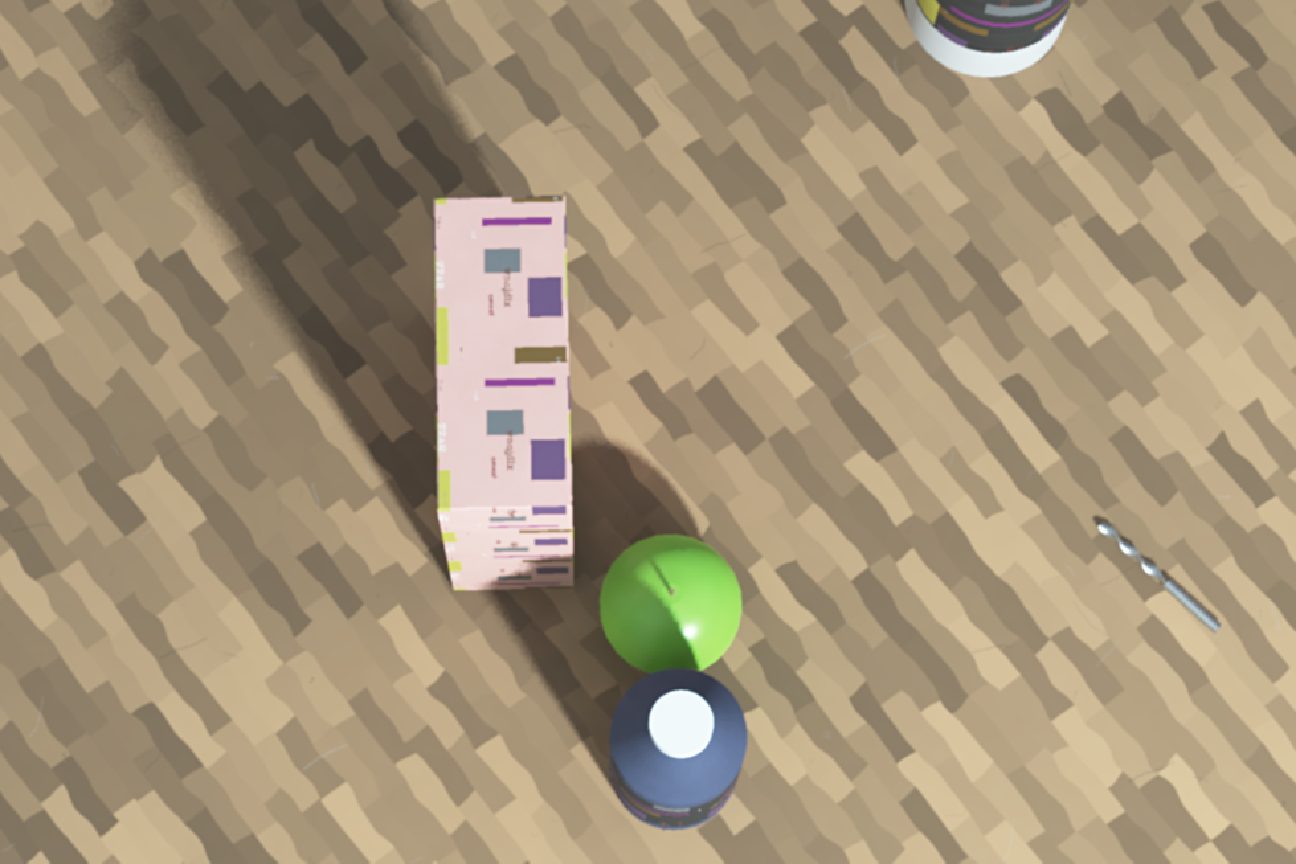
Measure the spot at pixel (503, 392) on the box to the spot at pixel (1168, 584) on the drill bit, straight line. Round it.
40 cm
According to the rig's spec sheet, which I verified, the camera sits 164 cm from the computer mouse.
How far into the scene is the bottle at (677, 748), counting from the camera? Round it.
170 cm
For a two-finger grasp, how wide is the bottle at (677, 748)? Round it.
7 cm
